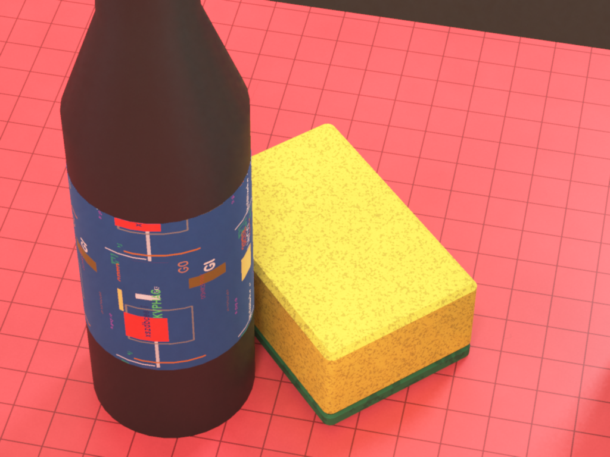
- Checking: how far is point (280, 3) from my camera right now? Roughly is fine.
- 85 cm
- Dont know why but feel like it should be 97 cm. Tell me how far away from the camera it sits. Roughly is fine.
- 85 cm
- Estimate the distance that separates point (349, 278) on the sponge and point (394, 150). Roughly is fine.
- 11 cm
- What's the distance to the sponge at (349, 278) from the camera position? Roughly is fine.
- 69 cm
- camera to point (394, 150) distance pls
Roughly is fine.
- 79 cm
